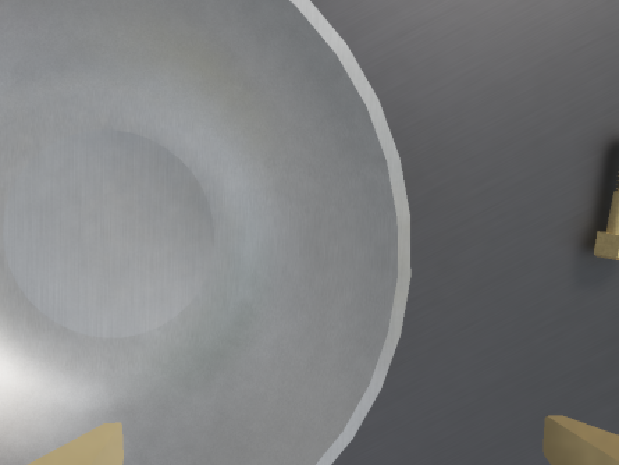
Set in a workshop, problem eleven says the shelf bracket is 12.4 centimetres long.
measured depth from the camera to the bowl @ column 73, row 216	18.1 centimetres
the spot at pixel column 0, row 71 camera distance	16.5 centimetres
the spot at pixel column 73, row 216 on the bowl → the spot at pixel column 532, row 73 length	14.5 centimetres
